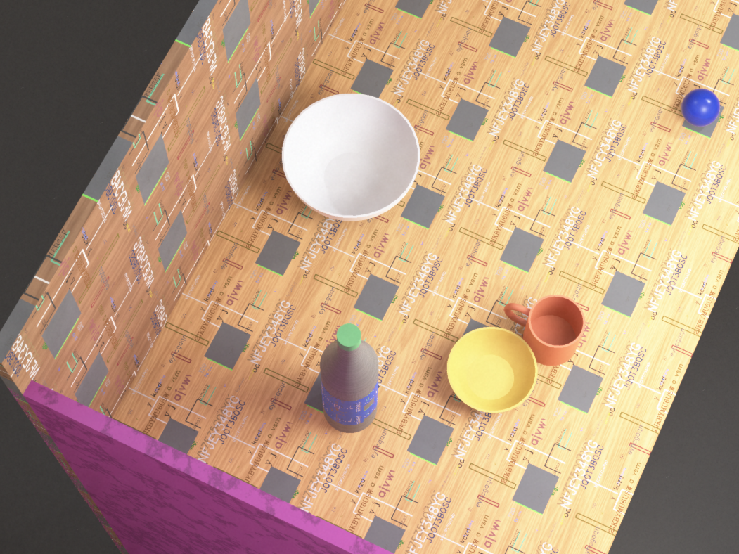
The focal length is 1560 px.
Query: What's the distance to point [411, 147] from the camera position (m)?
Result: I'd estimate 2.27 m.
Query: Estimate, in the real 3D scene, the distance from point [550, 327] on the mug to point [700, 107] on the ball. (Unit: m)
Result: The distance is about 0.4 m.
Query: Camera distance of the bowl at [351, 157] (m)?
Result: It's roughly 2.32 m from the lens.
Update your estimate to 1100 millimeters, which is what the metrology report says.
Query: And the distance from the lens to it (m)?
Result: The camera is 1.1 m from the bowl at [351, 157].
